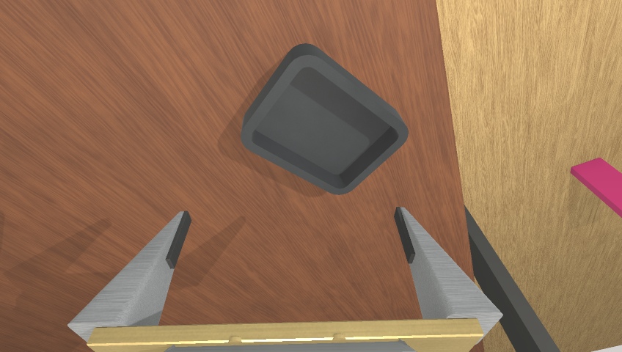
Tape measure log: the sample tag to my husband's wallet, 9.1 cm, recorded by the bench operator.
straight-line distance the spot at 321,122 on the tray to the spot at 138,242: 21.8 cm
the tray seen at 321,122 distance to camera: 22.6 cm
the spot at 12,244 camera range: 28.5 cm
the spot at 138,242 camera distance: 29.9 cm
